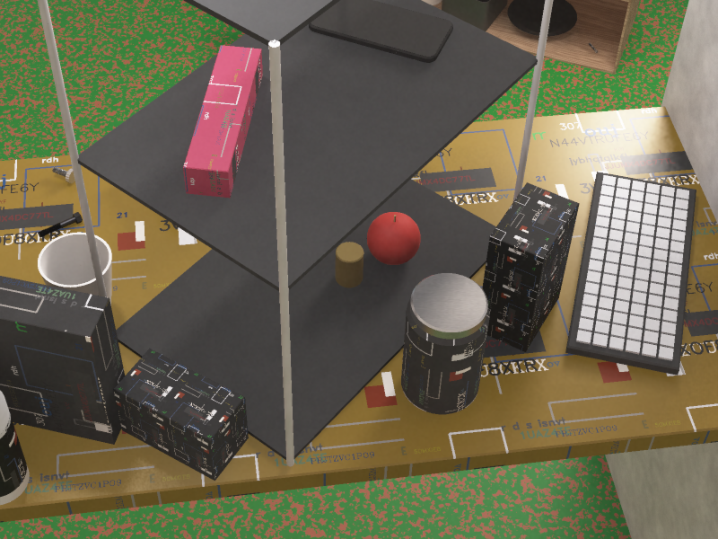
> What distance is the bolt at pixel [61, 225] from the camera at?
approx. 1.58 m
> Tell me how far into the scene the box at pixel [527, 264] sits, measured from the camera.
approx. 1.37 m
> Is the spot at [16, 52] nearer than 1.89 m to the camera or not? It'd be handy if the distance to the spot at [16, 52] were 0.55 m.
no
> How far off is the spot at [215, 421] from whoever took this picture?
approx. 1.31 m
